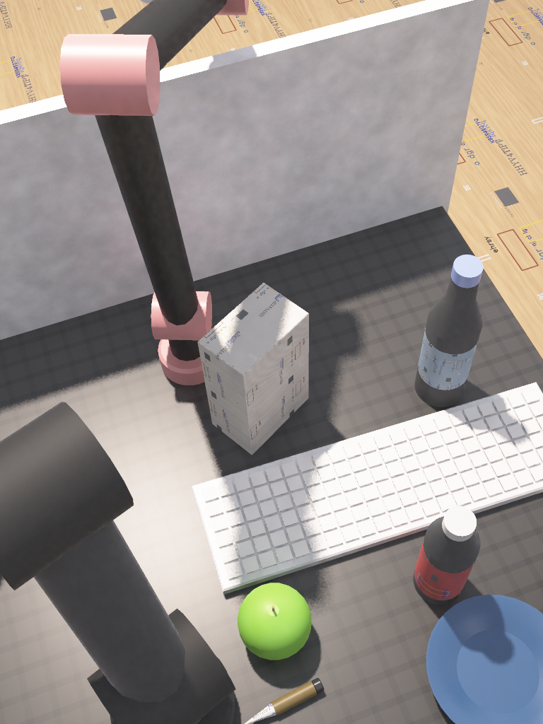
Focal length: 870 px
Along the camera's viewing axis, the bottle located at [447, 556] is 829 millimetres out.
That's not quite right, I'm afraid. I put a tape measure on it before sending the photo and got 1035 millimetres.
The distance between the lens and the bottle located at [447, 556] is 1035 millimetres.
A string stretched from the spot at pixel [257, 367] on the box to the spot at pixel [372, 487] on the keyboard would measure 257 millimetres.
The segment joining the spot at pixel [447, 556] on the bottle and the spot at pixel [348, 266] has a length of 599 millimetres.
